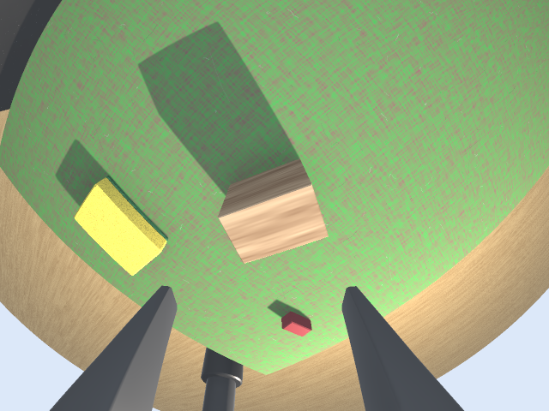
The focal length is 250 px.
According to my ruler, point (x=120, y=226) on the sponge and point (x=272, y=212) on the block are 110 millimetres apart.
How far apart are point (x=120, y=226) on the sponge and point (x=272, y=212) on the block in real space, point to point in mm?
I get 110 millimetres.
